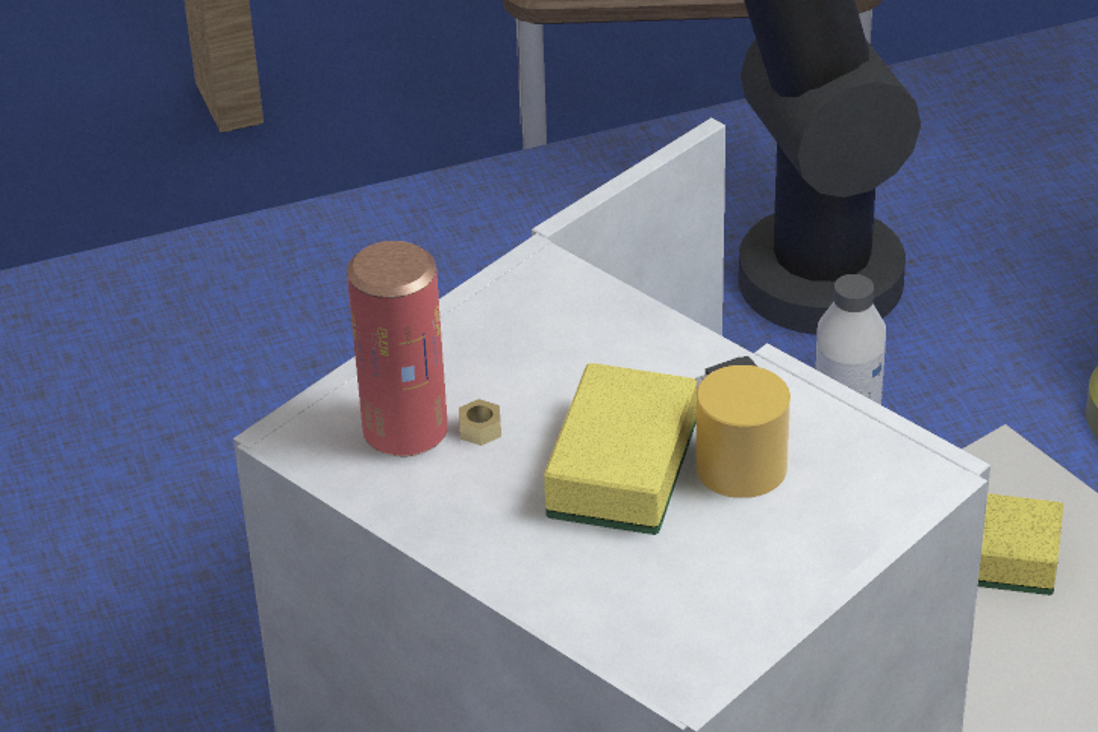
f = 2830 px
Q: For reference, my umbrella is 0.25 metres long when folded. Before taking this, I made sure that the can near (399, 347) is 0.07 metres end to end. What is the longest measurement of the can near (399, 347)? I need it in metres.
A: It's 0.07 metres long.
